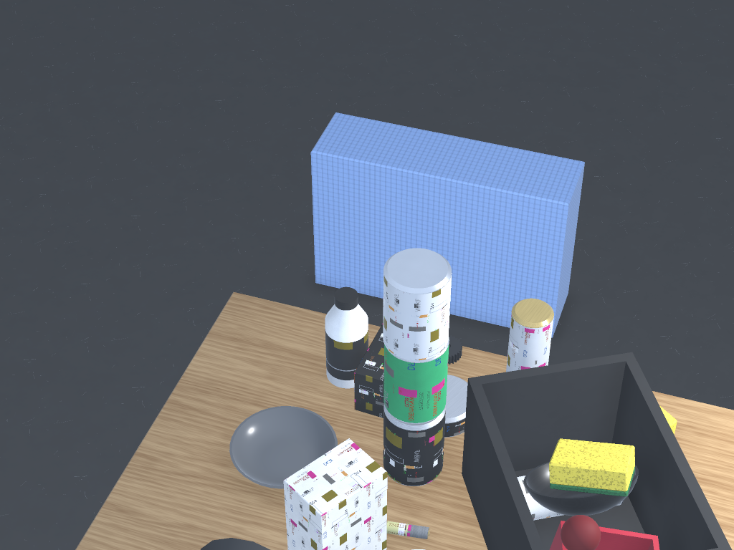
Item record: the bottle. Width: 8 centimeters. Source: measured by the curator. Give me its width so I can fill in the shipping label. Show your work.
Real size ≈ 8.0 cm, as given
No estimate is needed, so the answer is 8.0 cm.
